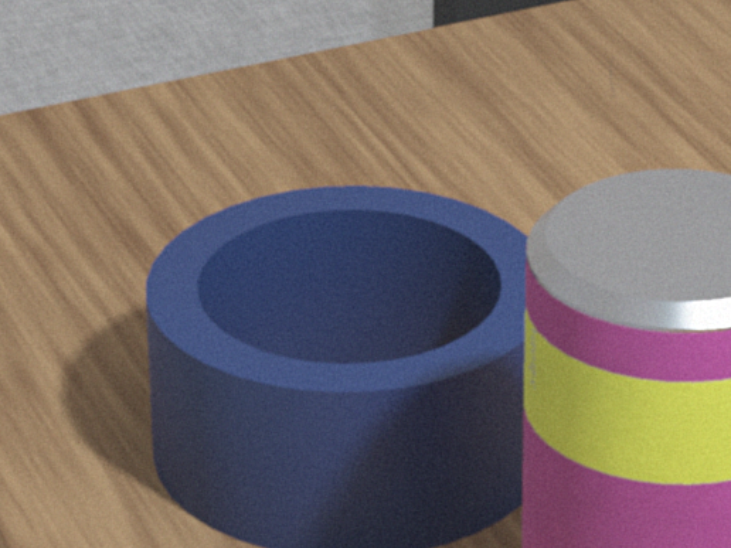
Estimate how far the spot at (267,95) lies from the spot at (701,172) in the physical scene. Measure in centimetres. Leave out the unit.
31.7
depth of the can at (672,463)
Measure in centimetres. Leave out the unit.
80.2
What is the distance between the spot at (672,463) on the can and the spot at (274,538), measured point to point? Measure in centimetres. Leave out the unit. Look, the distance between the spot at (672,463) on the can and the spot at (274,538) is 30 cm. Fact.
30
